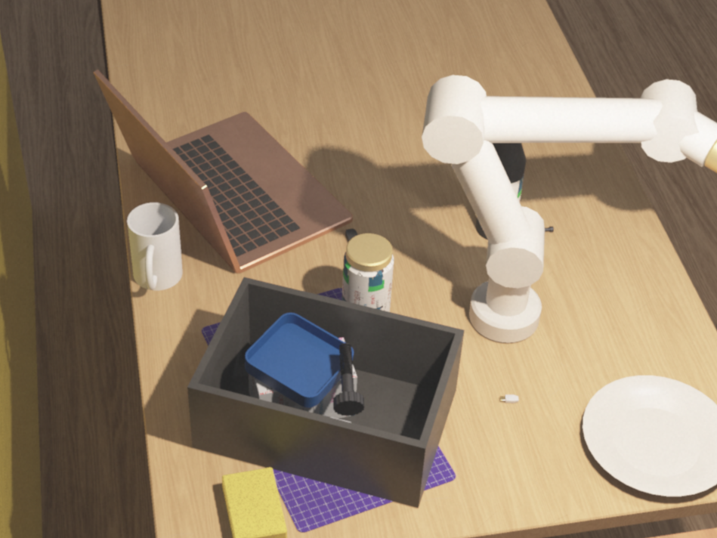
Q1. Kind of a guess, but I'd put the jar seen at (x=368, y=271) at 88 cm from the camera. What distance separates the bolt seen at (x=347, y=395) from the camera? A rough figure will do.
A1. Roughly 162 cm

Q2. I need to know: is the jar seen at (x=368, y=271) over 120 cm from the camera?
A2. Yes

